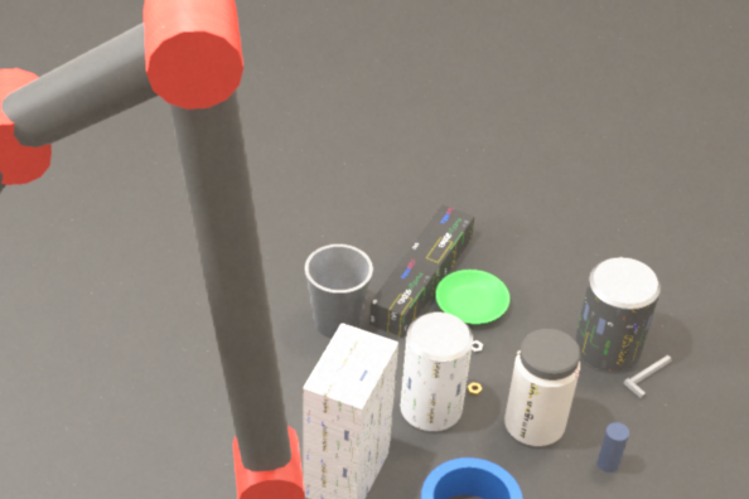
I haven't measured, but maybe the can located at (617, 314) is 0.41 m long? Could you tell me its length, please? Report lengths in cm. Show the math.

Depth ≈ 144.9 cm
Edge pixels: (603, 370), (630, 260)
Span in pixels = √((630 - 603)² + (370 - 260)²) = 113 px
Focal length ≈ 1350 px
Actual span = depth × span in pixels / focal length = 144.9 × 113 / 1350 = 12.1 cm
